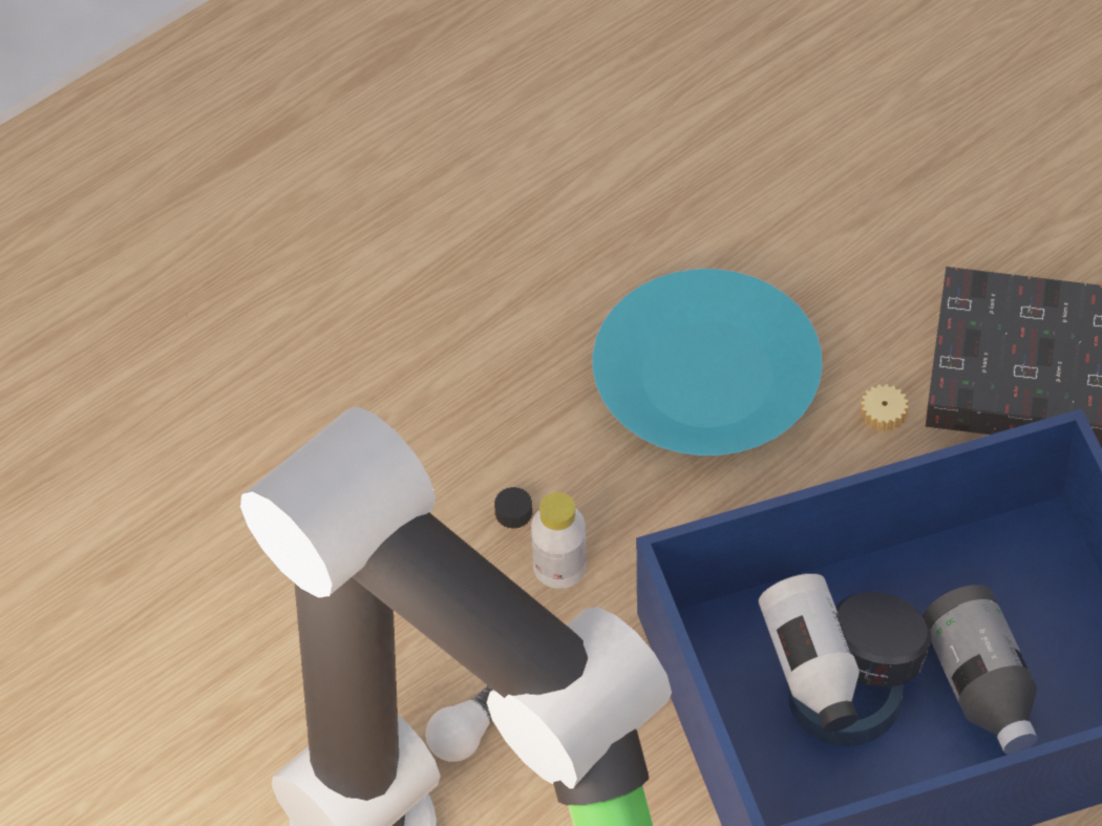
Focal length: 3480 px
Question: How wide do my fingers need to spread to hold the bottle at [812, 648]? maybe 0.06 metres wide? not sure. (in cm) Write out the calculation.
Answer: Depth ≈ 283.4 cm
Opposite edges: (782, 666), (847, 642)
Span in the image = √((847 − 782)² + (666 − 642)²) = 69 px
Actual span = depth × span in the image / focal length = 283.4 × 69 / 3480 = 5.6 cm
